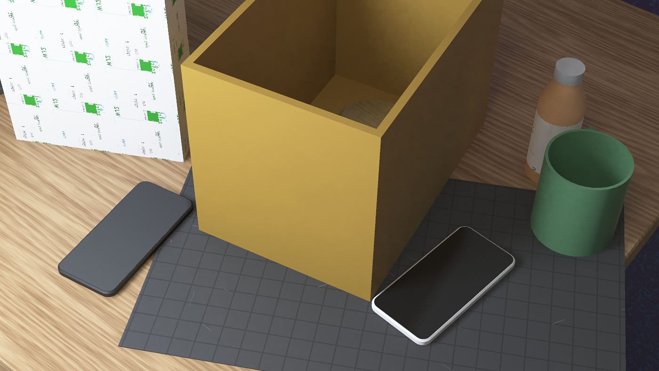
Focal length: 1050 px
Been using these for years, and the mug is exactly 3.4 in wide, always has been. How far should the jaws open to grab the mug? 3.4 in
